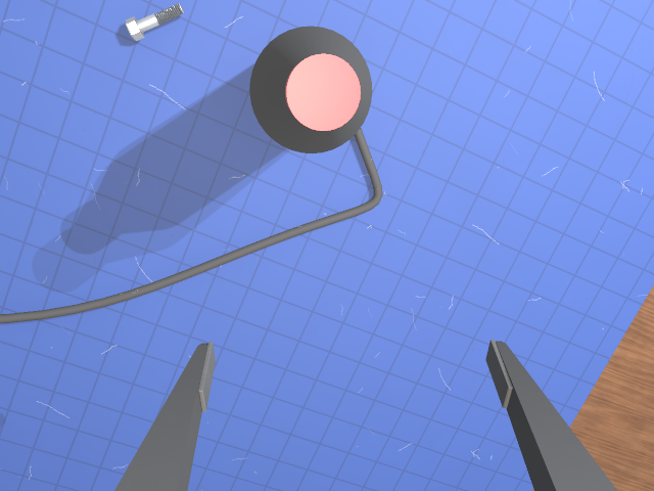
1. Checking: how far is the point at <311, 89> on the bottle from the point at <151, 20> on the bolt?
I get 20 cm.
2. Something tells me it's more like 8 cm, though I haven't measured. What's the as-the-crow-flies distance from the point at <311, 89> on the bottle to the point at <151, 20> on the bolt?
Somewhere around 20 cm.
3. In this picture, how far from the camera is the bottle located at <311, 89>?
Maybe 23 cm.
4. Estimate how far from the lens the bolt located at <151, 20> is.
The bolt located at <151, 20> sits about 38 cm away.
